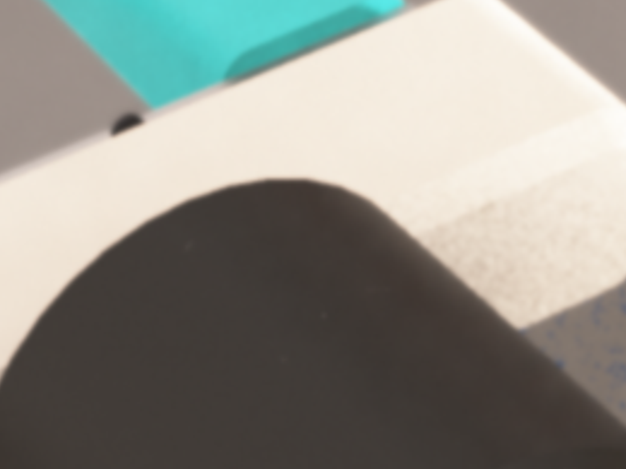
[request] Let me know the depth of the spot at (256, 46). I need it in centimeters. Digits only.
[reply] 83.1
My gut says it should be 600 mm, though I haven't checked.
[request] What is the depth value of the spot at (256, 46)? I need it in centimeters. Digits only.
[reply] 83.1
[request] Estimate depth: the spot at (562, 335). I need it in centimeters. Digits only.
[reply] 118.3
